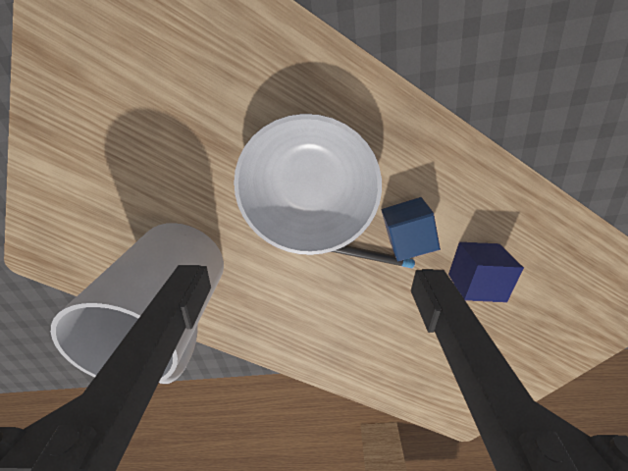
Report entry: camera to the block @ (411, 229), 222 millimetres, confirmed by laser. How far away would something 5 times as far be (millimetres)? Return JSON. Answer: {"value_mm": 1110}
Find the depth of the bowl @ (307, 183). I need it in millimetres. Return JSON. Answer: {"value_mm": 239}
